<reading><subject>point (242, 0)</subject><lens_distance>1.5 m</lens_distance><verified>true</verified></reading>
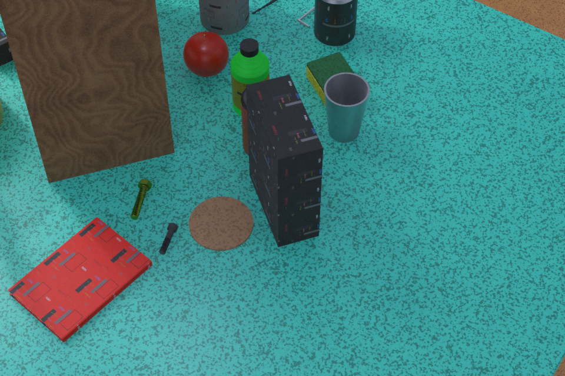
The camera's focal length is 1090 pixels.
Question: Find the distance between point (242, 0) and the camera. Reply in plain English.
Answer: 1.5 m.

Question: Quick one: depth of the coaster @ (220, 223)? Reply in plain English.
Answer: The camera is 1.34 m from the coaster @ (220, 223).

